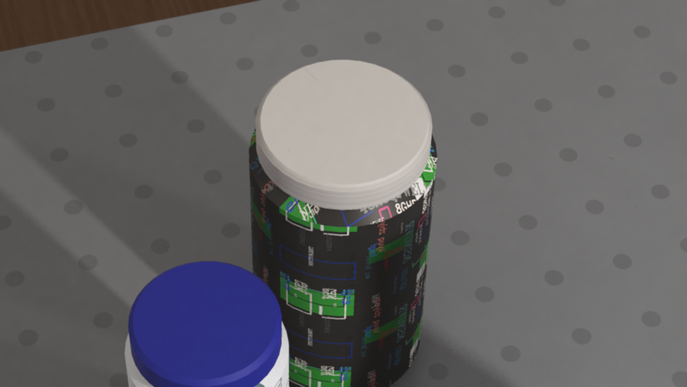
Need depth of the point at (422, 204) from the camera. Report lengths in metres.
Depth: 0.71 m.
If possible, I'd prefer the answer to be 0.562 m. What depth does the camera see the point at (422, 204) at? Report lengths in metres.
Looks like 0.71 m.
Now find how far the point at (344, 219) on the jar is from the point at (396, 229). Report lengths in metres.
Estimated: 0.025 m.
